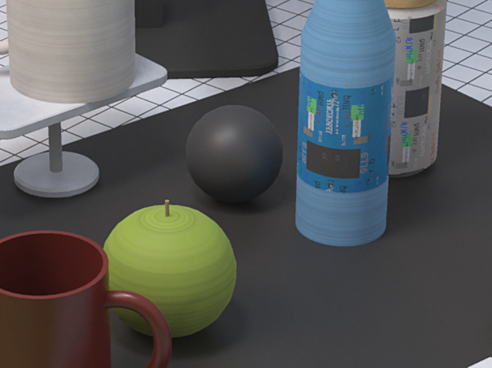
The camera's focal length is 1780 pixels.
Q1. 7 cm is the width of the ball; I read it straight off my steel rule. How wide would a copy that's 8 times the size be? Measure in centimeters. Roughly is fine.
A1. 56 cm

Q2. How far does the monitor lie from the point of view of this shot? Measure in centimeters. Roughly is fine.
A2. 163 cm

